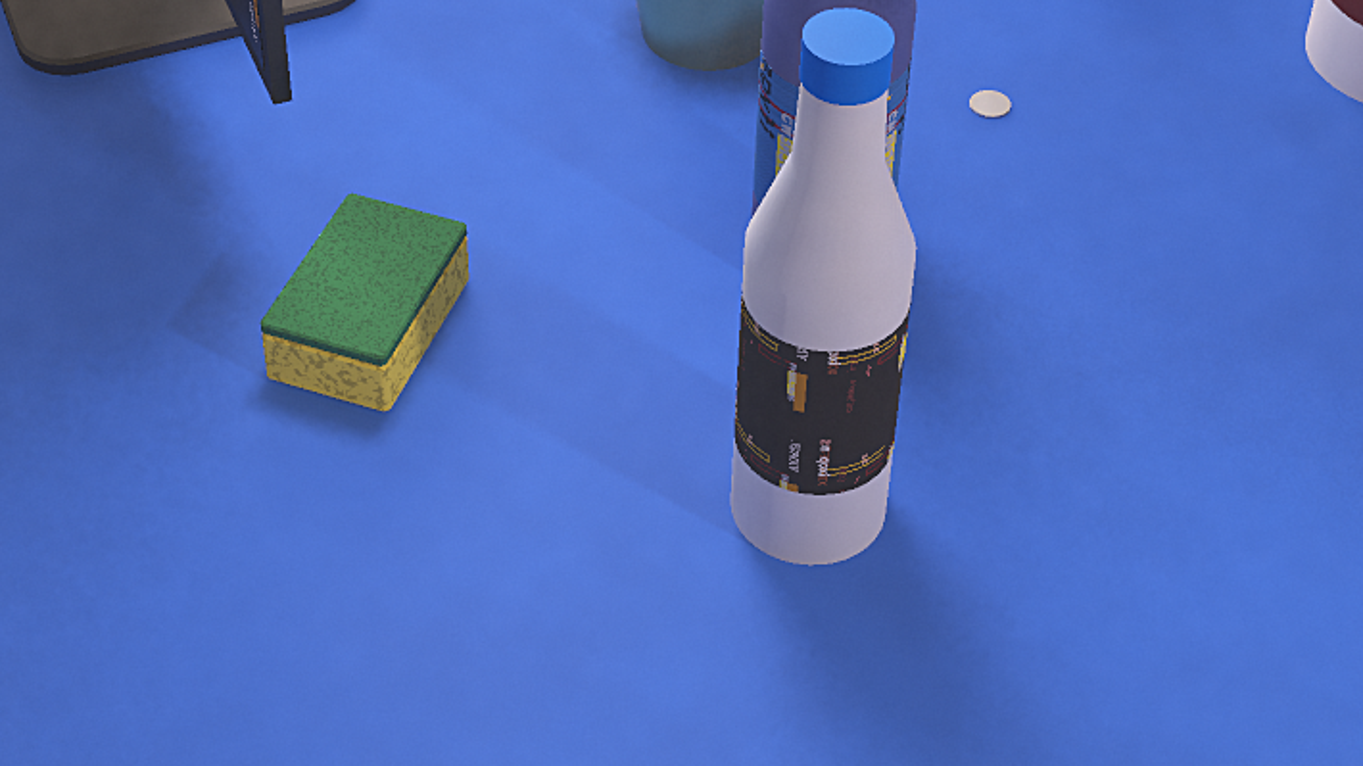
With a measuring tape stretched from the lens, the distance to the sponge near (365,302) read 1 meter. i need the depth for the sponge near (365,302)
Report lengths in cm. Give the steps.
Distance = 100.0 cm (given)
There's nothing to calculate: the depth is 100.0 cm.
